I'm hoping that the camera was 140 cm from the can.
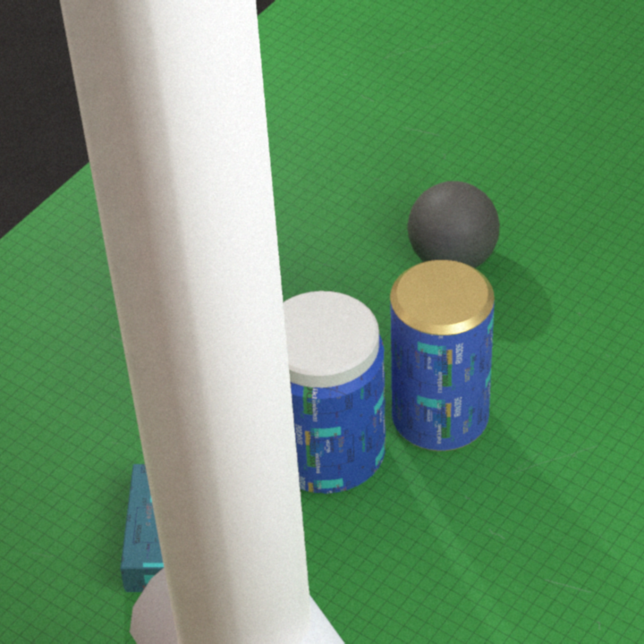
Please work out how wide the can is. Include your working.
Distance ≈ 123.2 cm
Edges: (391, 355), (491, 355)
Size in the image = 491 − 391 = 100 px
Focal length ≈ 1910 px
True size = distance × size in the image ÷ focal length = 123.2 × 100 ÷ 1910 = 6.5 cm
